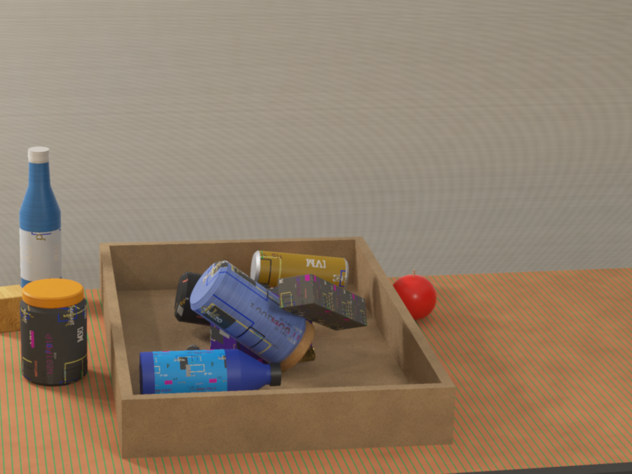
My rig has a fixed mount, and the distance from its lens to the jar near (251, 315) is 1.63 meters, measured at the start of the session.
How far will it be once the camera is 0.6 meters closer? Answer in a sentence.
Going by the figure you gave, it's 1.03 meters.
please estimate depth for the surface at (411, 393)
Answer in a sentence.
The range from the camera to the surface at (411, 393) is 1.56 meters.
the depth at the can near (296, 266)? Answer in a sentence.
The camera sees the can near (296, 266) at a depth of 1.84 meters.
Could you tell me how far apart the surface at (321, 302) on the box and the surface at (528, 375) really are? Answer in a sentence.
The vector from the surface at (321, 302) on the box to the surface at (528, 375) has a length of 0.26 meters.
